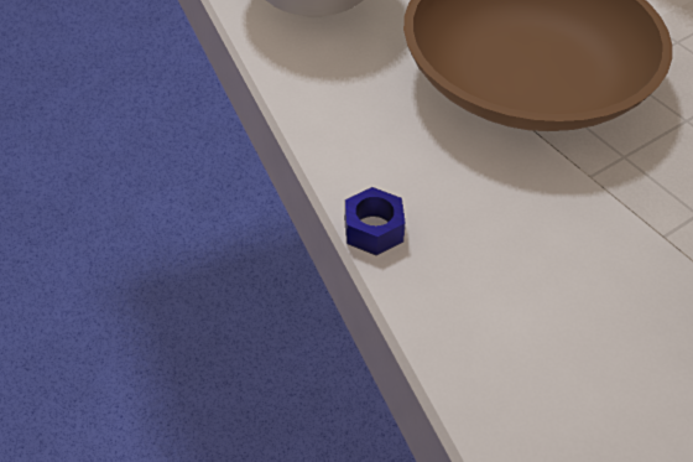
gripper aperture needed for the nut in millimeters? About 17 millimeters
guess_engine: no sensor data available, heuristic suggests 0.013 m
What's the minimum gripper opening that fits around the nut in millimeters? About 17 millimeters
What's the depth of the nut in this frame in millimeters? About 279 millimeters
